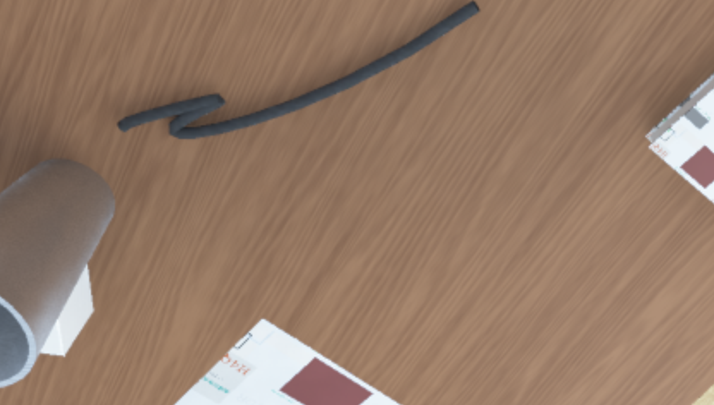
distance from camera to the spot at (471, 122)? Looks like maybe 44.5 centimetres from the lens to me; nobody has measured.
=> approx. 41.3 centimetres
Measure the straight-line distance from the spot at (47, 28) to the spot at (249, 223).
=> approx. 13.9 centimetres
